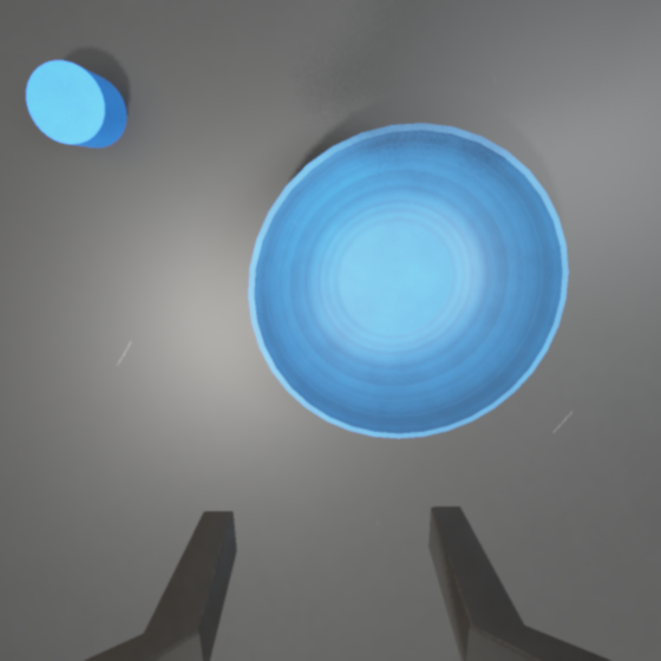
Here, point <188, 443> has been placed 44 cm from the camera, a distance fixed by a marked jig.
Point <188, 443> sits 44 cm from the camera.
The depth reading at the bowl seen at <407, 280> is 39.4 cm.
